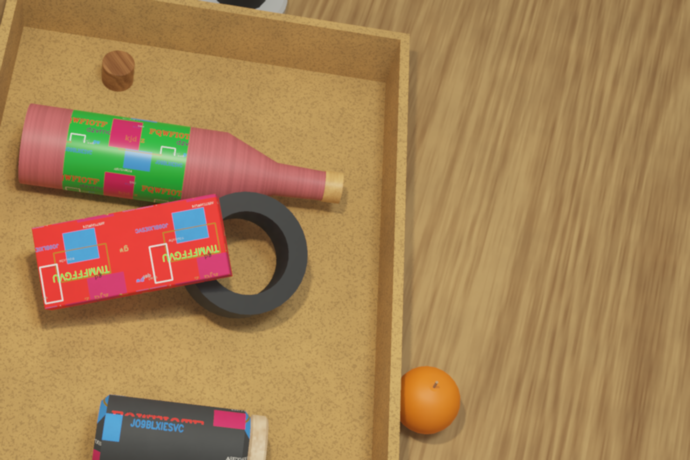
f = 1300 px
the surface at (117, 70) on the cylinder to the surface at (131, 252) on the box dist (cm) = 25
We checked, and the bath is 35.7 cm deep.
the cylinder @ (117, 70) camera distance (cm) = 130
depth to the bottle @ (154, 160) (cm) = 120.1
